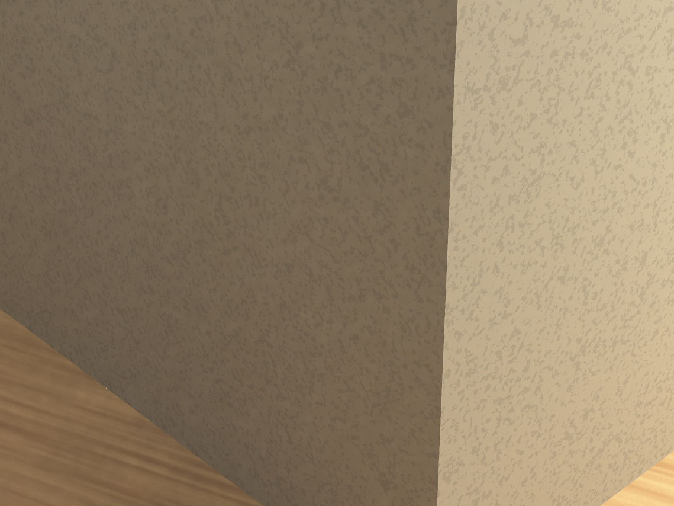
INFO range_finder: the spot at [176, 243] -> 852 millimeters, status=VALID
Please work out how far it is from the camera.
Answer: 852 millimeters
